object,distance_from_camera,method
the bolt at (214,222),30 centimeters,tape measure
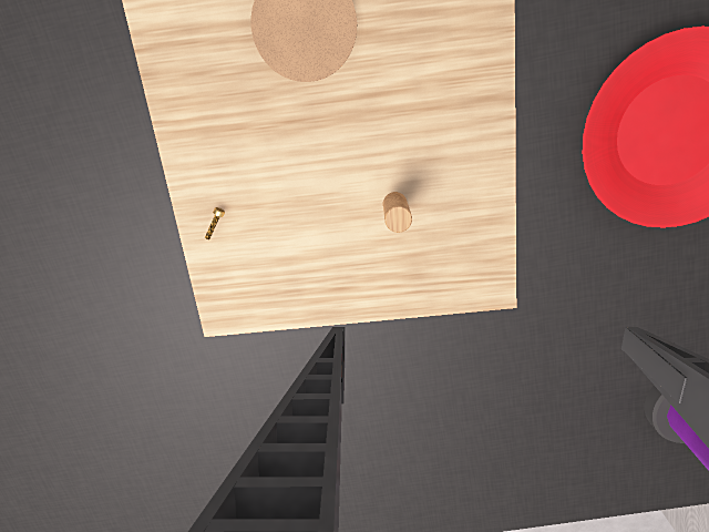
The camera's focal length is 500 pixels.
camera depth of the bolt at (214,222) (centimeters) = 30
